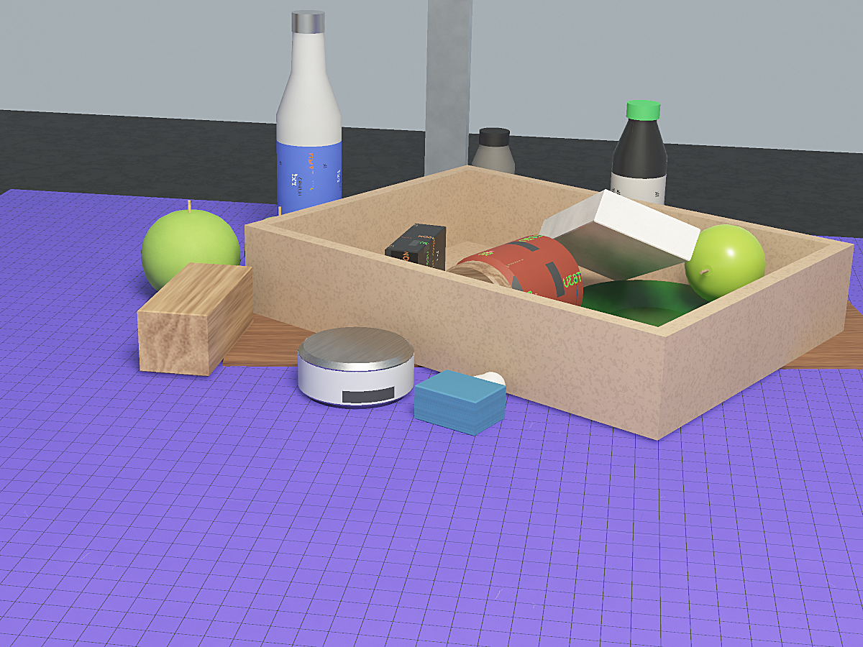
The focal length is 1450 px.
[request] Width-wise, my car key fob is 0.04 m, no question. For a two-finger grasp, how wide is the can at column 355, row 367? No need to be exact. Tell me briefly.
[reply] Just about 0.08 m.
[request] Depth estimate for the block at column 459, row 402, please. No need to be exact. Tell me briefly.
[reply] 0.99 m or so.
